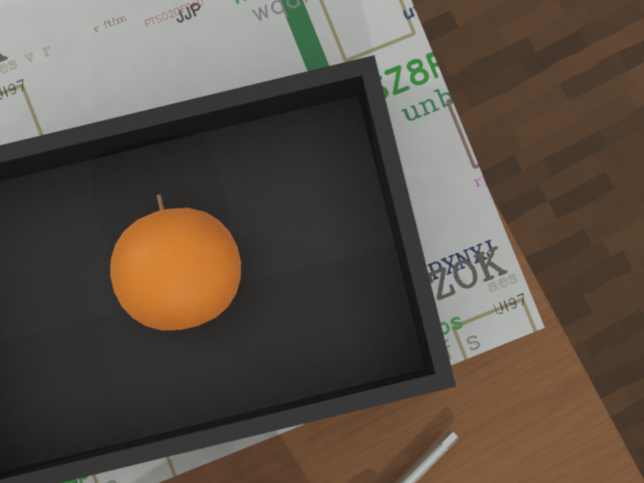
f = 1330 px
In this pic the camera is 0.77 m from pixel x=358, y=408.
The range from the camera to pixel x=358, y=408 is 0.77 m.
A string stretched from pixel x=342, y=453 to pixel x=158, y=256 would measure 0.18 m.
